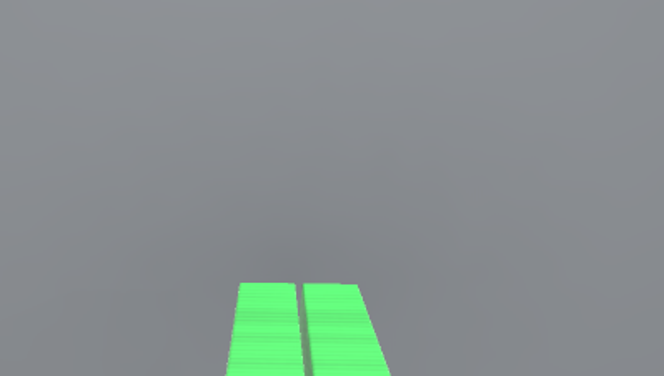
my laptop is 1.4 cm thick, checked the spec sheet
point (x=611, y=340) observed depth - 13 cm.
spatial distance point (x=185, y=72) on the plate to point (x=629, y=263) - 7 cm.
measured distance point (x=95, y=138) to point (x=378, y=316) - 5 cm.
